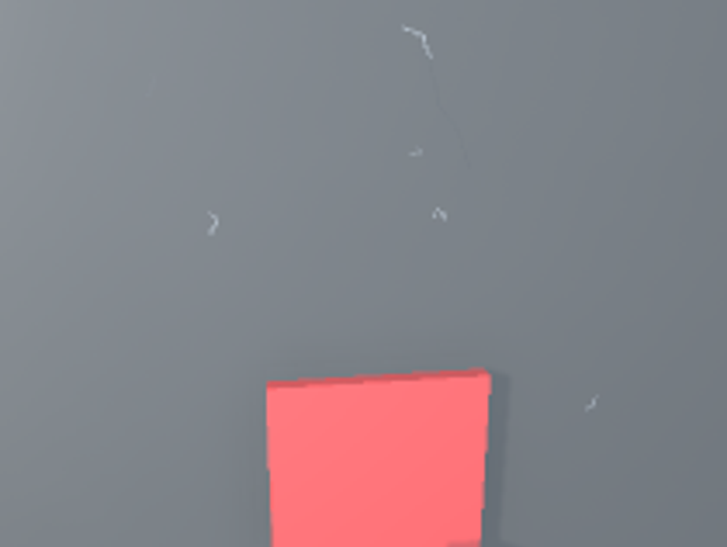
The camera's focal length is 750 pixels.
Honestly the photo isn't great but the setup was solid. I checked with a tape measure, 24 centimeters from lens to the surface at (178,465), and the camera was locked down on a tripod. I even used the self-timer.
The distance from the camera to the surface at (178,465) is 24 centimeters.
